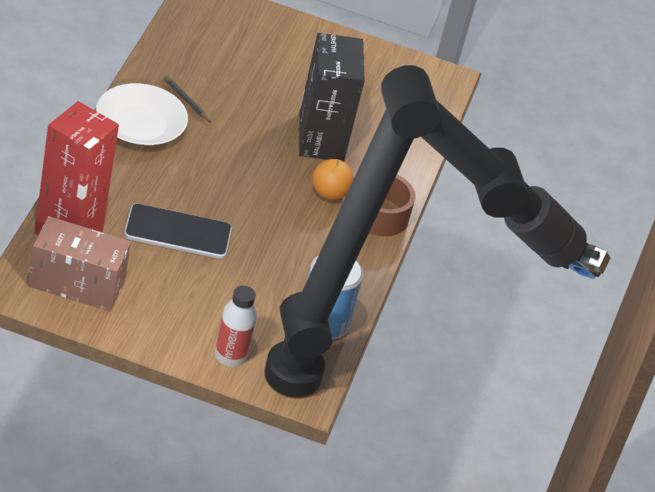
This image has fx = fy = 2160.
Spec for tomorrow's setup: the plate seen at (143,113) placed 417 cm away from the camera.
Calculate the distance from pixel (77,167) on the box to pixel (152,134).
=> 33 cm
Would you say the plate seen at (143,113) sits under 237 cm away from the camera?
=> no
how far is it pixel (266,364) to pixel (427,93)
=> 52 cm
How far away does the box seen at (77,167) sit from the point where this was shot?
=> 295 cm
